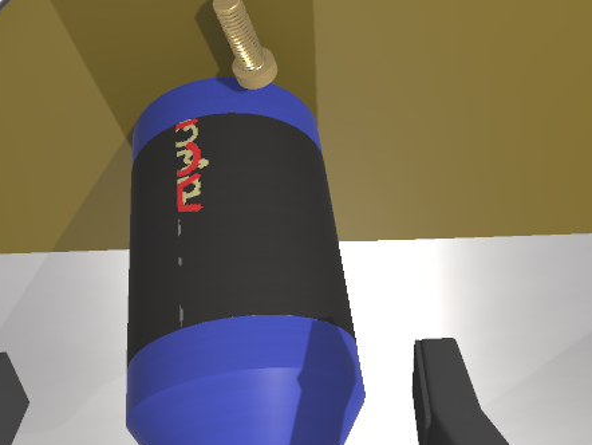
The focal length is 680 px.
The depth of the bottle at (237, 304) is 16 centimetres.
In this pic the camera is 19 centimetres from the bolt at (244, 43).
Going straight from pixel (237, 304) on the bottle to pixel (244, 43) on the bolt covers 7 centimetres.
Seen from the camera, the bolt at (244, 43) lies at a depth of 19 centimetres.
